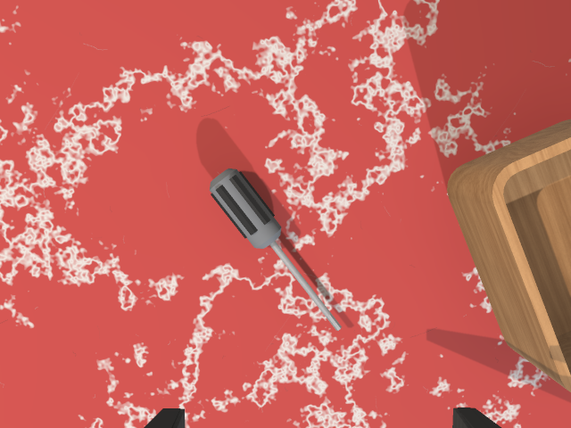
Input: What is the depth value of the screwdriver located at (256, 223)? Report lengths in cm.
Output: 22.9 cm
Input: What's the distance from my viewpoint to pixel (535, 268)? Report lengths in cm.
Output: 25.2 cm
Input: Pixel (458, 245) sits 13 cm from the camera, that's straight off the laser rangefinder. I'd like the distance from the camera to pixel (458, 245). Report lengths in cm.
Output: 13 cm
